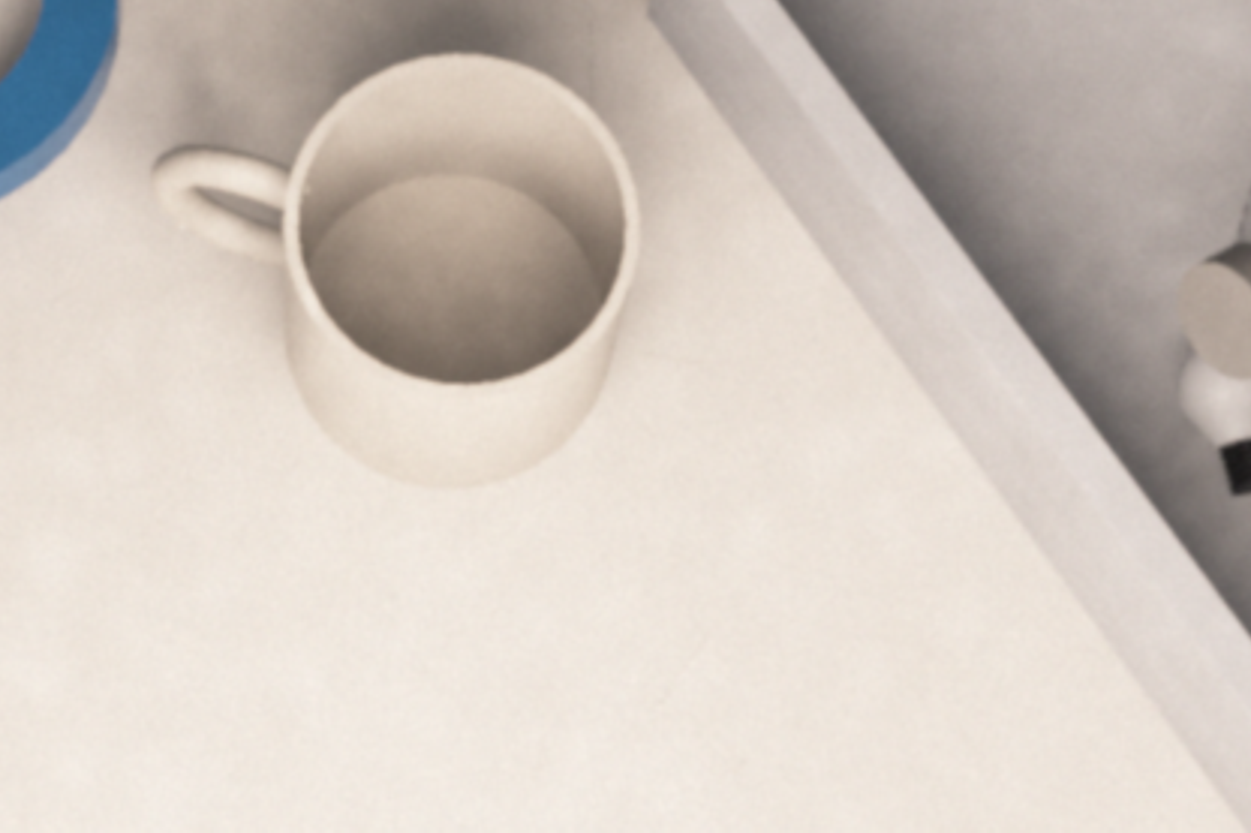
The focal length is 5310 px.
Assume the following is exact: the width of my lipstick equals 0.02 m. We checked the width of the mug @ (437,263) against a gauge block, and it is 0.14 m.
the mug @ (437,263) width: 0.14 m
